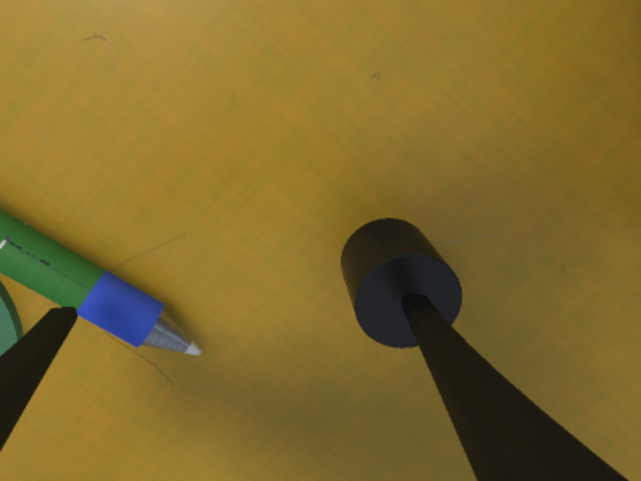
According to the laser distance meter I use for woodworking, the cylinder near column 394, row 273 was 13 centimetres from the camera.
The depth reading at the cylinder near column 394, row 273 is 13 centimetres.
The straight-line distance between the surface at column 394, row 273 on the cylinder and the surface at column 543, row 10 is 8.8 centimetres.
